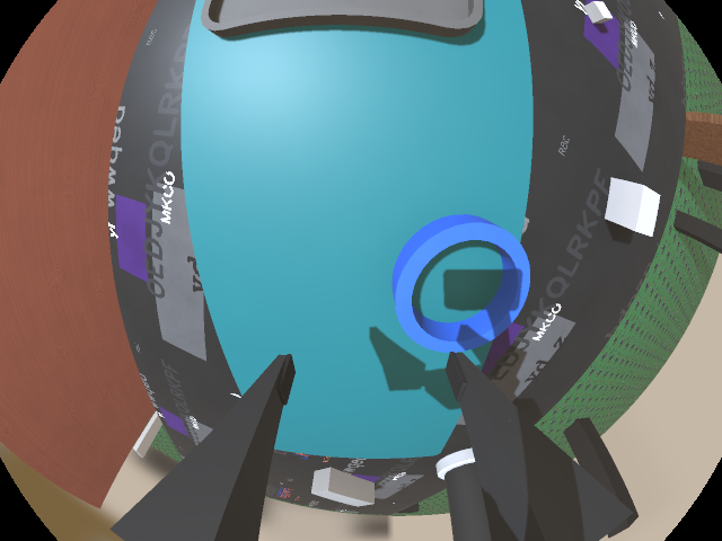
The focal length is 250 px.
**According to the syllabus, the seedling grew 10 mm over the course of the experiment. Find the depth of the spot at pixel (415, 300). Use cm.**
About 18.3cm.

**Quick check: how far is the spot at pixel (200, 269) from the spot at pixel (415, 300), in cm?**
About 17.4cm.

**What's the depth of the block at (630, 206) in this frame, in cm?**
About 11.6cm.

